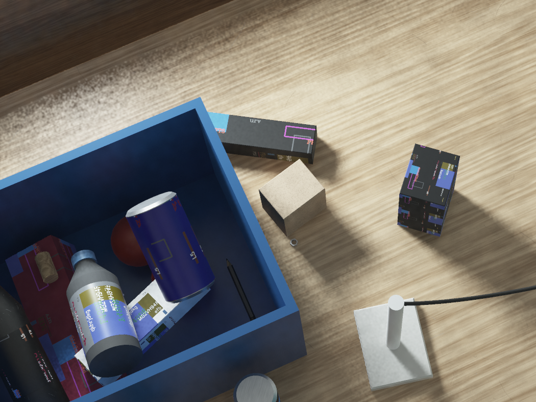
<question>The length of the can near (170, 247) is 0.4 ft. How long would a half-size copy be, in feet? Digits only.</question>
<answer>0.2</answer>
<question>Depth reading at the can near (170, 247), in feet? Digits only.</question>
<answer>4.8</answer>
